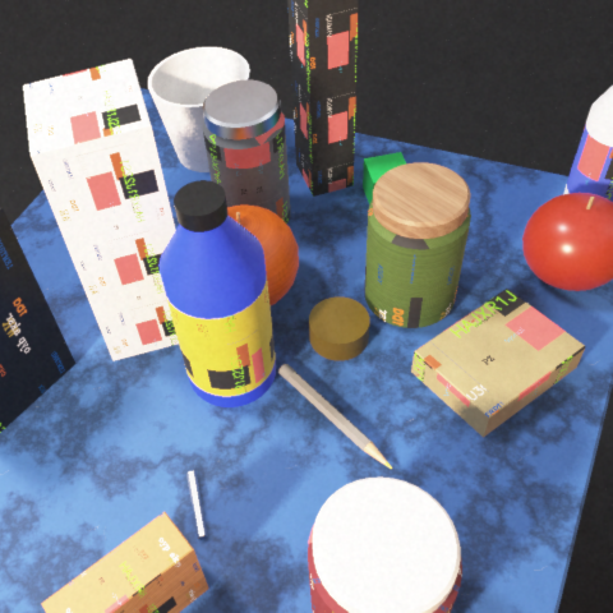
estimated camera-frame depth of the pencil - 50.8 cm
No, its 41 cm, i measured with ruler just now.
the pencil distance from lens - 41 cm
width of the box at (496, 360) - 7.5 cm
